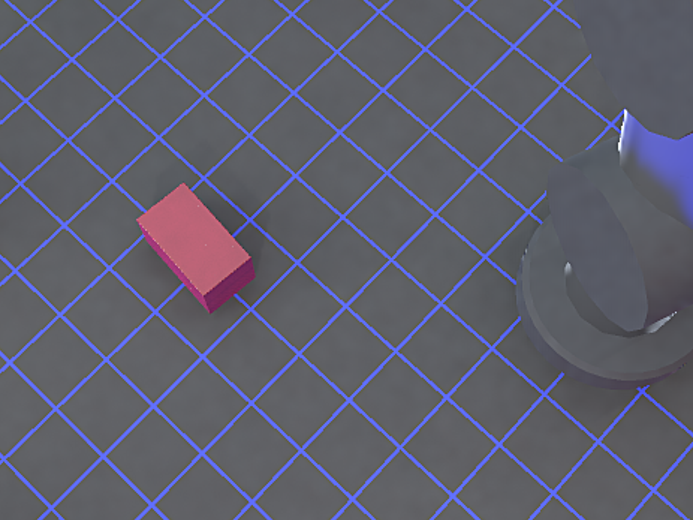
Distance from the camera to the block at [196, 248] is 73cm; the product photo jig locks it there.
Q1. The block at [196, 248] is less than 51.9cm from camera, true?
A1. no

